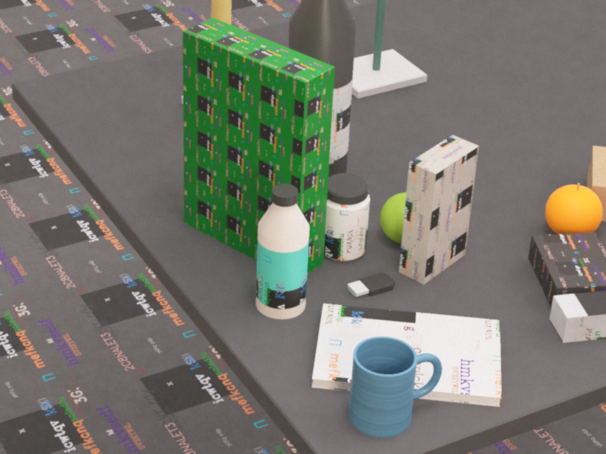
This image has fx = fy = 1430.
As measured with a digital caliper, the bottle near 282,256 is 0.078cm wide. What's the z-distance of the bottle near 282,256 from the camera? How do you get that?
0.078cm can't be right, so I'll go by the picture.
Real size: about 5.9 cm
Edges: (257, 250), (307, 252)
Apparent size = sqrt((307 - 257)^2 + (252 - 250)^2) = 50 px
Distance from the camera = focal length * real size / apparent size = 1430 * 5.9 / 50 = 168.7 cm
